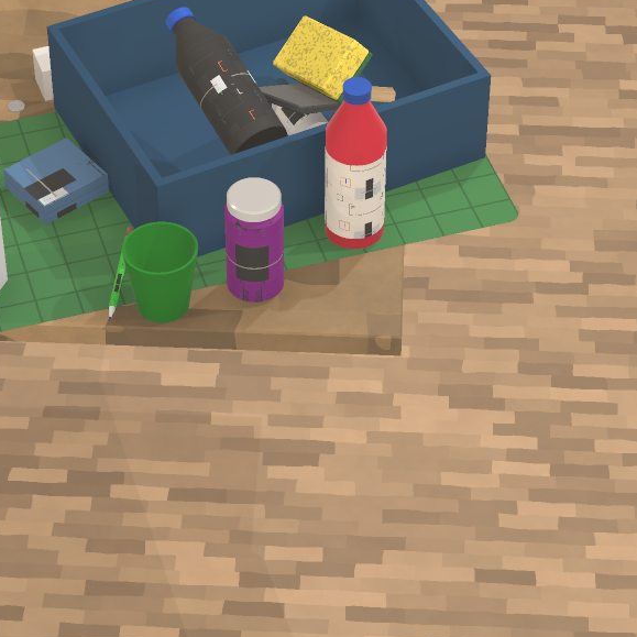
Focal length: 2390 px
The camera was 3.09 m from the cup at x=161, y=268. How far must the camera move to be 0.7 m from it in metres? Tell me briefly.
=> It works out to 2.39 m.
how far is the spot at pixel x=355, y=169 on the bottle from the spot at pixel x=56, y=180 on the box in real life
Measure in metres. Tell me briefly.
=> Straight line: 0.42 m.
